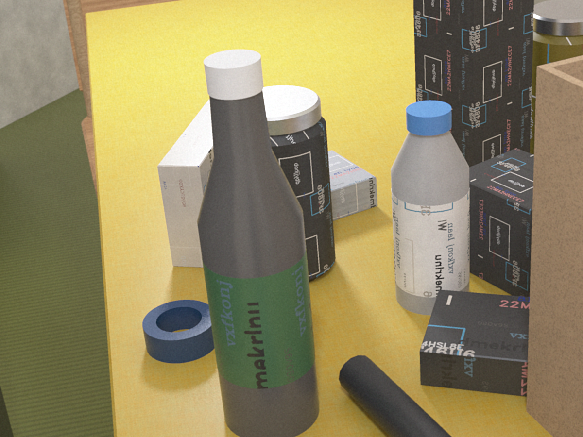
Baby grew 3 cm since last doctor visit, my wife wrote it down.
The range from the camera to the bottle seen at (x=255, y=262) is 56 cm.
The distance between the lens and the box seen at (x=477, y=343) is 64 cm.
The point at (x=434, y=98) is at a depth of 87 cm.
